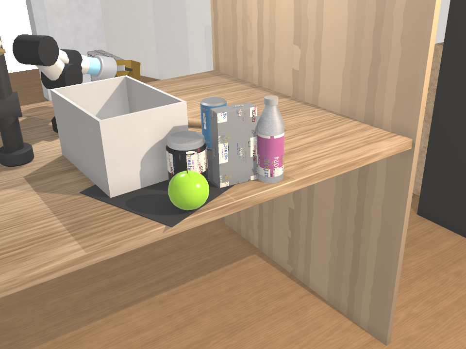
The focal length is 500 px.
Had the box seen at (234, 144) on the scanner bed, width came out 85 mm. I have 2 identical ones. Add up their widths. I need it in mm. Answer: 170 mm.
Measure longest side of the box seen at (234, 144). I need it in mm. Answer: 150 mm.
